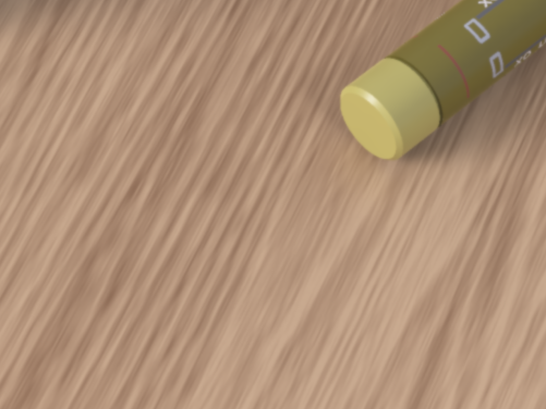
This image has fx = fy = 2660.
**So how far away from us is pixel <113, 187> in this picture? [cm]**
about 54.8 cm

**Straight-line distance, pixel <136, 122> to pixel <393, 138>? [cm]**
about 5.6 cm

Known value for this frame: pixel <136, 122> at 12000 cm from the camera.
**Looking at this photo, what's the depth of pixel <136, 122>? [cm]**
12000 cm can't be right. It looks like about 55.8 cm.

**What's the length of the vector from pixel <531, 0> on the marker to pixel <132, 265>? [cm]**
about 10 cm

